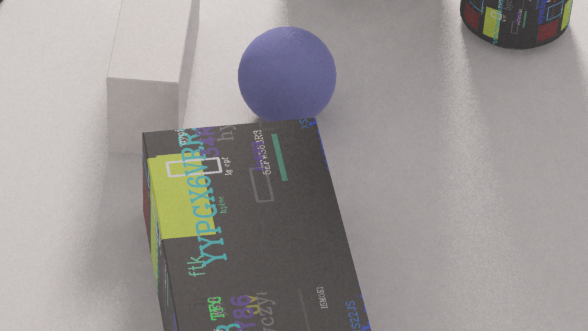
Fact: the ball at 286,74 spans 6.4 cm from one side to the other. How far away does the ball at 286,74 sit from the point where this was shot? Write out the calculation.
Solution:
True span = 6.4 cm (from the question)
Opposite edges: (237, 77), (335, 68)
Span in the image = sqrt((335 - 237)^2 + (77 - 68)^2) = 98 px
Focal length ≈ 2180 px
Distance = focal length * true span / span in the image = 2180 * 6.4 / 98 = 142.4 cm
